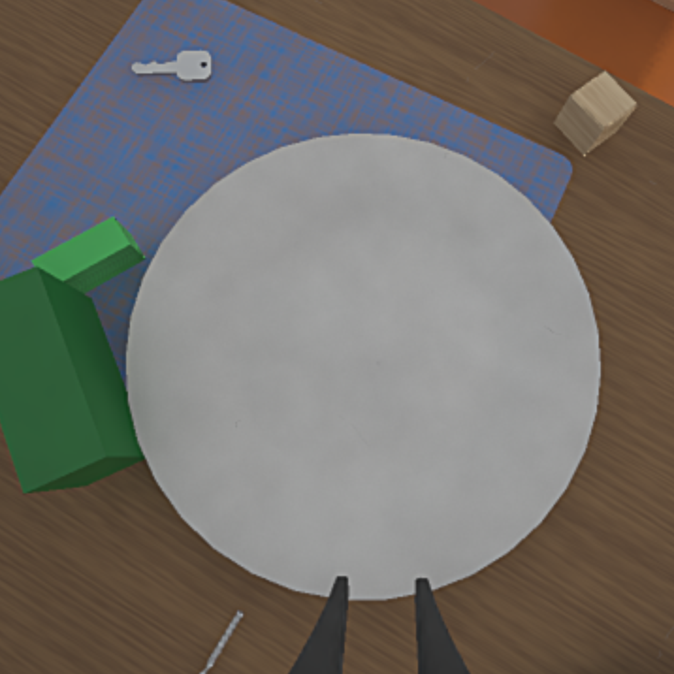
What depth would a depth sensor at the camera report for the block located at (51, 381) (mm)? 235 millimeters.
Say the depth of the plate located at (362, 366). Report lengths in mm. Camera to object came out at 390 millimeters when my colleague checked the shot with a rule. 390 millimeters.
